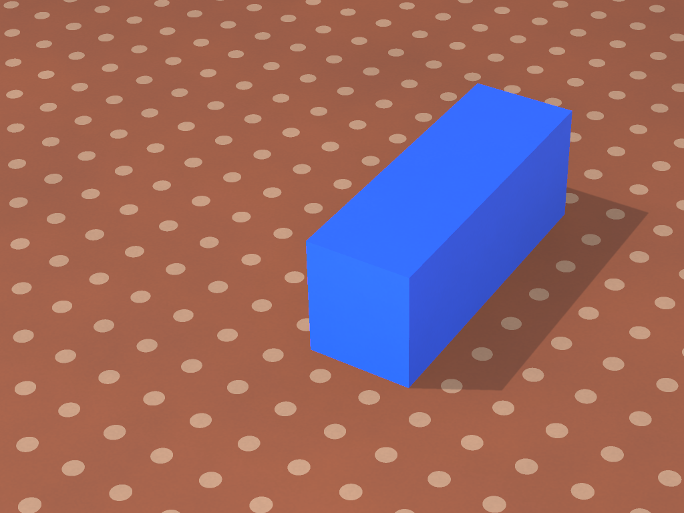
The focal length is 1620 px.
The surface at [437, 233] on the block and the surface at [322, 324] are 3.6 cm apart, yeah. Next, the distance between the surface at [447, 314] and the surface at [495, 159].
~4.2 cm

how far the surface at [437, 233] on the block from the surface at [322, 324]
3.6 cm

